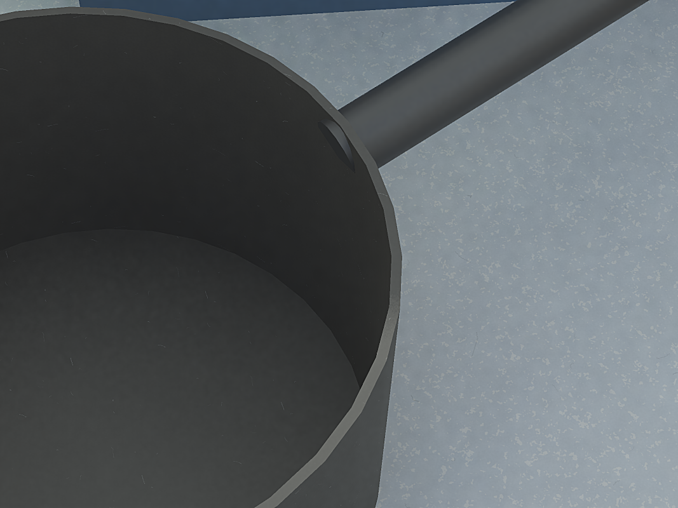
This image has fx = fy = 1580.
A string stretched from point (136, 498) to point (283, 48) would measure 21 cm.
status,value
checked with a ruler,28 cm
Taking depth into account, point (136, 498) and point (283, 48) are 28 cm apart.
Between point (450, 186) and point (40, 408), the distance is 24 cm.
